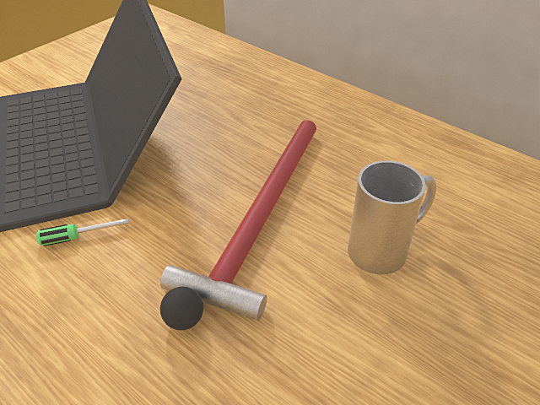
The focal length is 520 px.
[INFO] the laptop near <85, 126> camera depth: 30.1 inches.
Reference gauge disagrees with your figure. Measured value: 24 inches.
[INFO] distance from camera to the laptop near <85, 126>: 24 inches.
